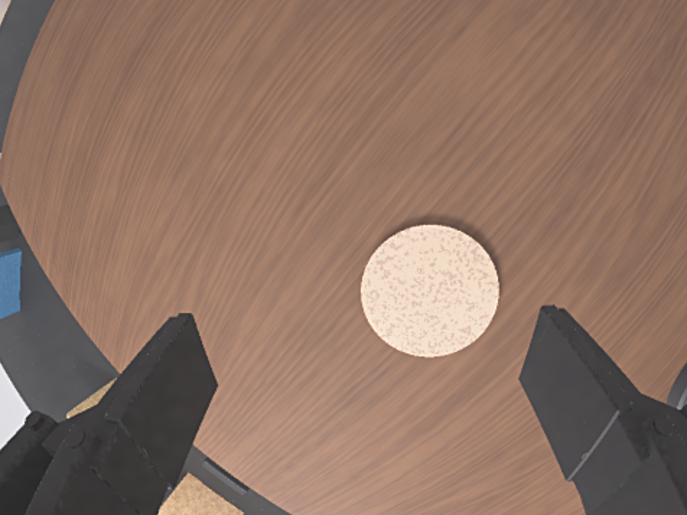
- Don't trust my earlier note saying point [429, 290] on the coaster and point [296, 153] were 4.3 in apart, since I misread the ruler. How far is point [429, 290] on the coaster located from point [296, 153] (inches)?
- 4.7 in.
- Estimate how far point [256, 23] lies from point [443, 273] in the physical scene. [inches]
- 8.4 in.
